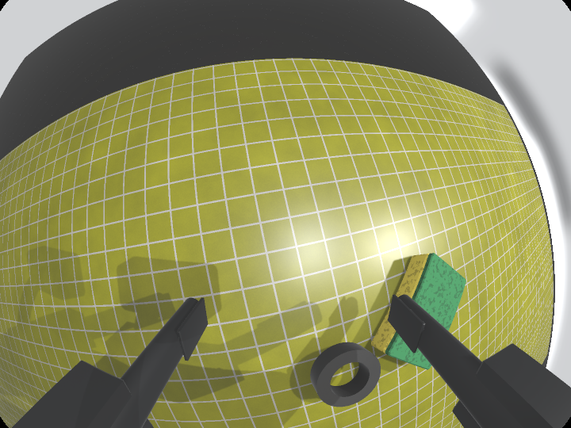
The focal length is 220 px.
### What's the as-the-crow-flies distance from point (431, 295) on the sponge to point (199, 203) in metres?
About 0.195 m.

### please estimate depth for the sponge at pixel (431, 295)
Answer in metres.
About 0.136 m.

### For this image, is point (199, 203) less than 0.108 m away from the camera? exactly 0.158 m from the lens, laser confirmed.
No.

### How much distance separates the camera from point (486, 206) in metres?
About 0.206 m.

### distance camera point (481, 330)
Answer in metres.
About 0.165 m.

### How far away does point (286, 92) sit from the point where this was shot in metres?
About 0.194 m.

